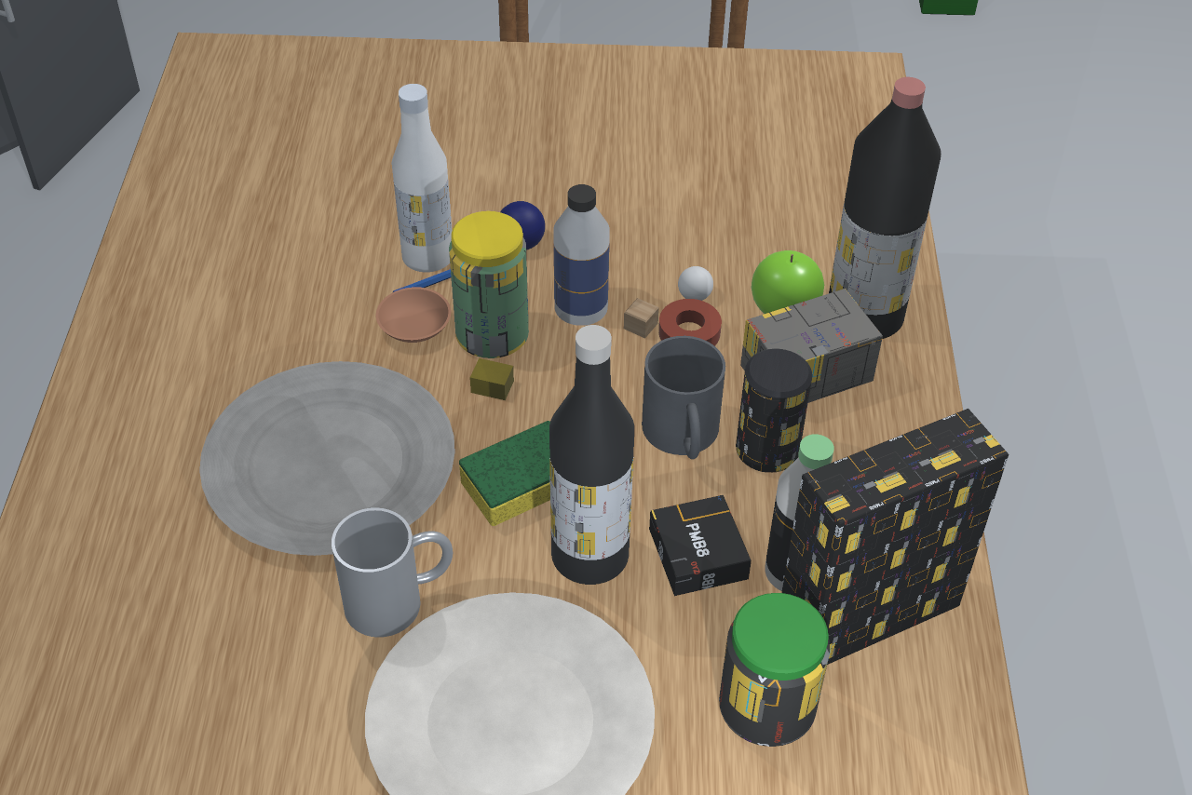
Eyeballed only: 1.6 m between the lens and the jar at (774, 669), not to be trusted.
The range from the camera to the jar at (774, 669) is 1.28 m.
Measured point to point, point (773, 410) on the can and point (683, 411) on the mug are 0.09 m apart.
